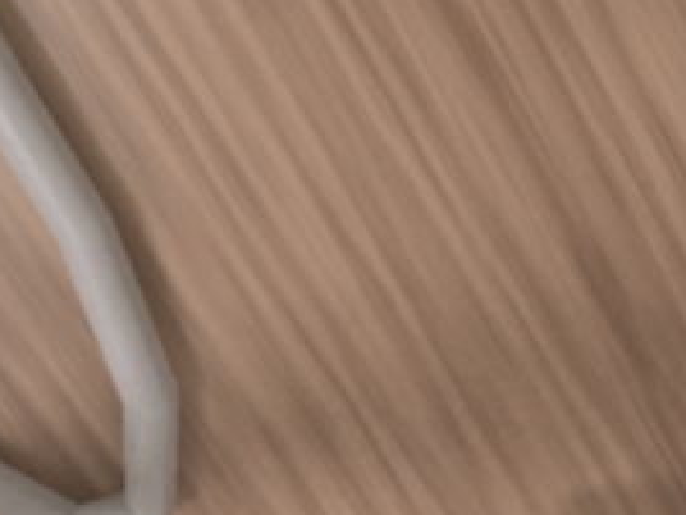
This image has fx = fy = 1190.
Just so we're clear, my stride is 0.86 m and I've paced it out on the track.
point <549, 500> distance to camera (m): 0.113
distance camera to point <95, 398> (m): 0.109
